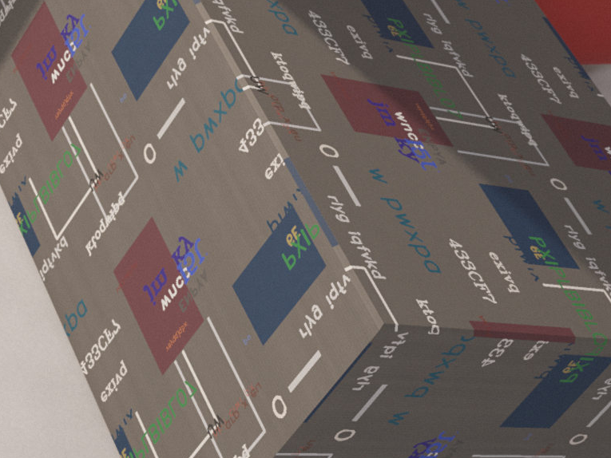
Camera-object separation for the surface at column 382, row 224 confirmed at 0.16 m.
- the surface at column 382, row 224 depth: 0.16 m
